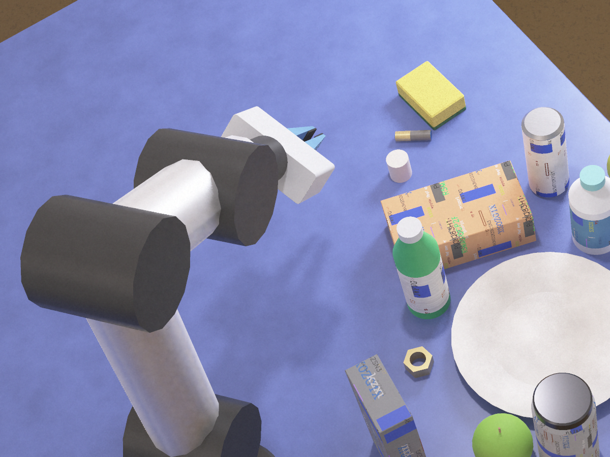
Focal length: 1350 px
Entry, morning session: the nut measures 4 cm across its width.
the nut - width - 4 cm.
